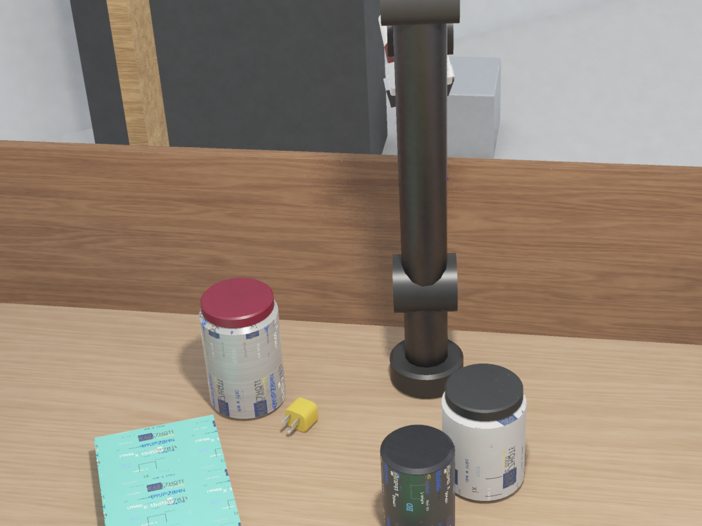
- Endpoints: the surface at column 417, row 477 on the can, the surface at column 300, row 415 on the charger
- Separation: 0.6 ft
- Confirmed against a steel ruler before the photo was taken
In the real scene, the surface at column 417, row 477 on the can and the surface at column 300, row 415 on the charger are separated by 0.6 ft, point to point.
